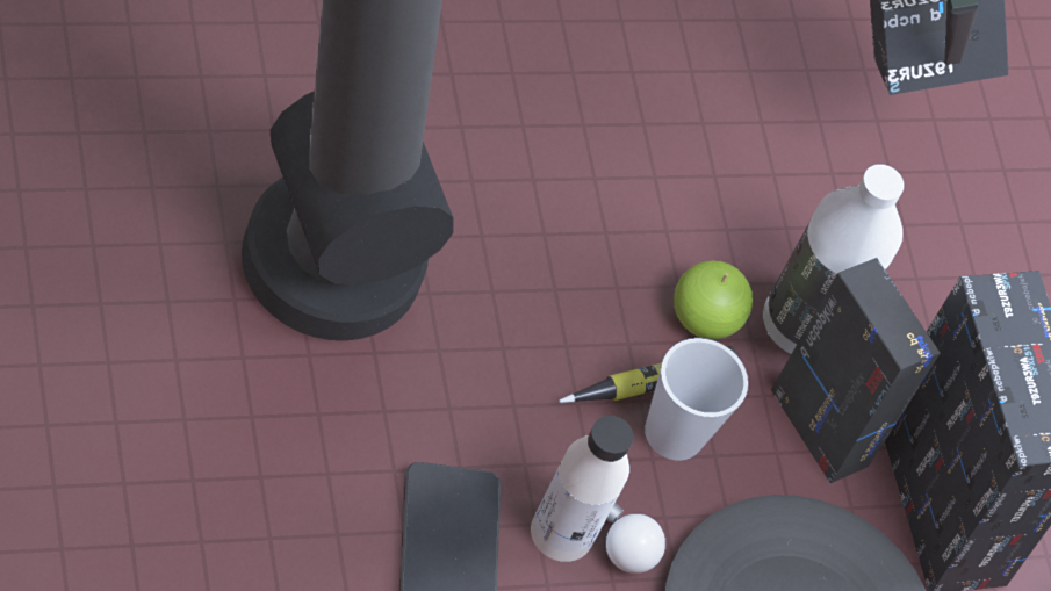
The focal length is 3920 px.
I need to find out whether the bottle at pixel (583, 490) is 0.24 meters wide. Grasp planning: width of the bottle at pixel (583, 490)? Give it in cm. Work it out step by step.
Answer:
Distance from the camera ≈ 277.2 cm
Edge pixels: (555, 473), (613, 502)
Size in the image = √((613 − 555)² + (502 − 473)²) = 65 px
Actual size = distance from the camera × size in the image ÷ focal length = 277.2 × 65 ÷ 3920 = 4.6 cm
